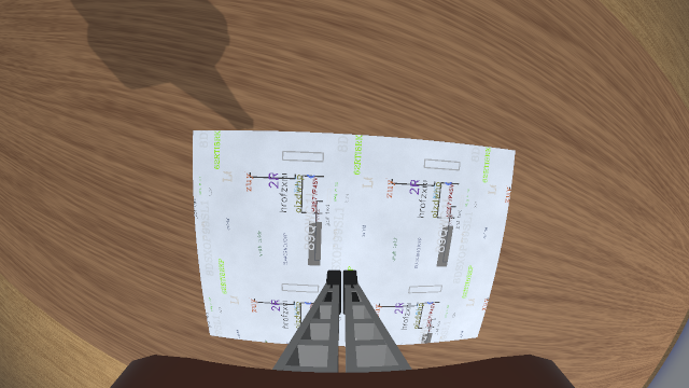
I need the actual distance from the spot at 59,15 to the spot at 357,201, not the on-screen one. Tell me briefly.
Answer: That's roughly 422 millimetres.
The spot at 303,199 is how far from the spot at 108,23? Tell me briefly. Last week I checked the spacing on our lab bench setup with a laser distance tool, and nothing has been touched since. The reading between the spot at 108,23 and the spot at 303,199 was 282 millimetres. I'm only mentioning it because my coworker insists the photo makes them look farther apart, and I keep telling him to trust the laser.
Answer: I get 282 millimetres.
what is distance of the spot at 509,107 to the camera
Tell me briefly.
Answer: It's 242 millimetres away.
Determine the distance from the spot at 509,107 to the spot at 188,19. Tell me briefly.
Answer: I get 309 millimetres.
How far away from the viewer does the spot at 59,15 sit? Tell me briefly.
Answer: That's 189 millimetres.
